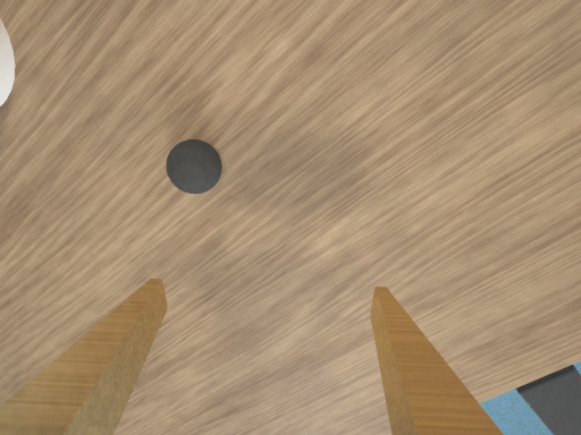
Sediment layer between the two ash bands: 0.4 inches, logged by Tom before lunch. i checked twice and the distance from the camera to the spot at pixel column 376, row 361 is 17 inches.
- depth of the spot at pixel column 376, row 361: 17 inches.
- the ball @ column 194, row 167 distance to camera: 11 inches.
